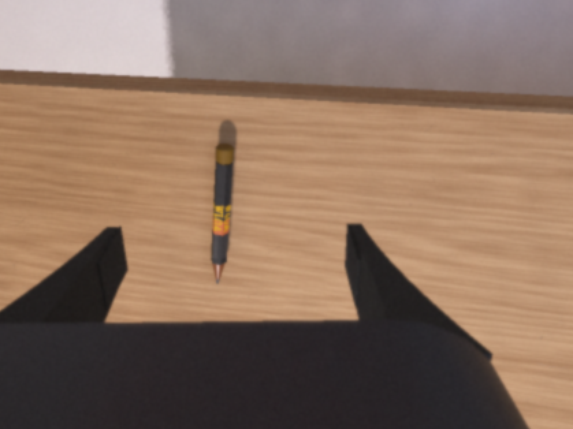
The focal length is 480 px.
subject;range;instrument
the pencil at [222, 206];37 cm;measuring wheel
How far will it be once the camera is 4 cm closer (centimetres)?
33 cm

